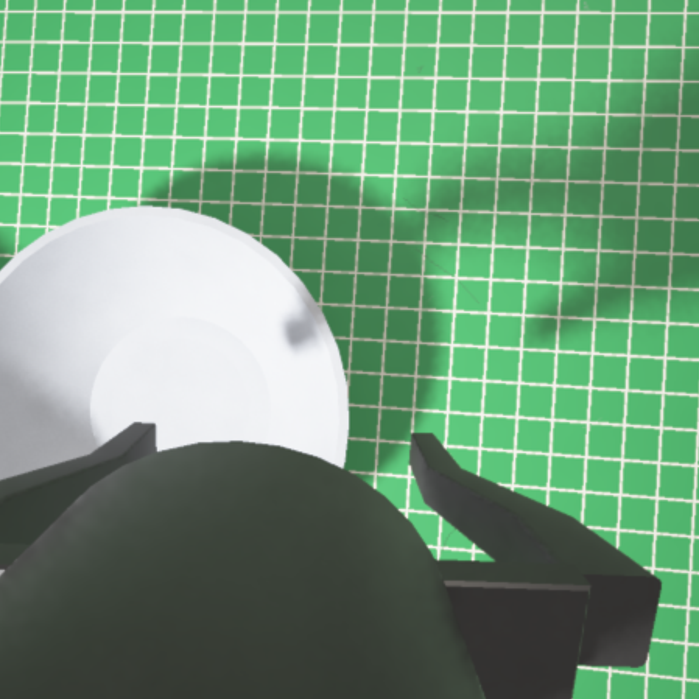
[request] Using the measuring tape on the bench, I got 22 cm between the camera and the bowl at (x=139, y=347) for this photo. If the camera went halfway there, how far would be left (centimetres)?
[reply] 11 cm
